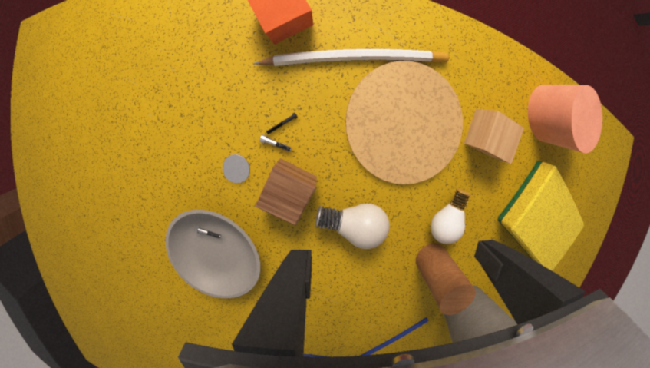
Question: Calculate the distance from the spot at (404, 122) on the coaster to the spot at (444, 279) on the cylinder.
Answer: 11.9 cm

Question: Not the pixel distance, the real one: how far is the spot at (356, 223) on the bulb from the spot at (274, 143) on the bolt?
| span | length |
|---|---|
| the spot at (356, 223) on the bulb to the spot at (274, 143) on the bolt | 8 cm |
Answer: 8 cm

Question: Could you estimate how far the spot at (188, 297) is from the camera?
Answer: 22.8 cm

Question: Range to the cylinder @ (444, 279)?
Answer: 16.4 cm

